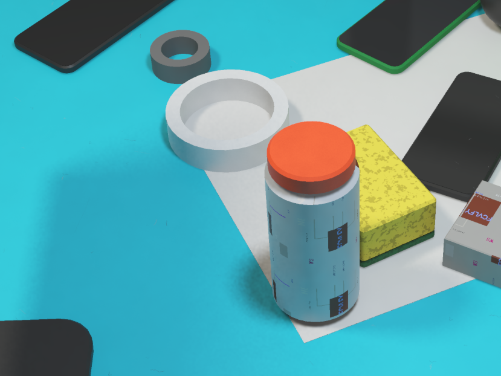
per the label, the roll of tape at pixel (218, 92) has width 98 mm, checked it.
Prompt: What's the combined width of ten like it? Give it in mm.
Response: 980 mm

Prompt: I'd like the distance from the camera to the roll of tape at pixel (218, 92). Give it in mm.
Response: 1068 mm

